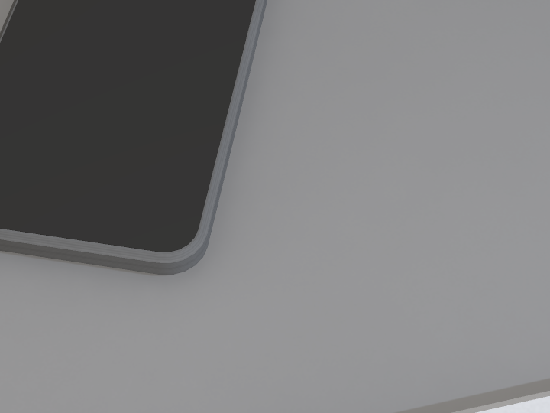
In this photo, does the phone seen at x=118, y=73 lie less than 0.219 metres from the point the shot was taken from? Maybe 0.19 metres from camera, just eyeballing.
No
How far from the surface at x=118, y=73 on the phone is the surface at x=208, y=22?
0.029 metres
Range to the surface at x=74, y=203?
0.276 metres
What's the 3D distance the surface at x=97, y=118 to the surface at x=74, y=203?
0.027 metres
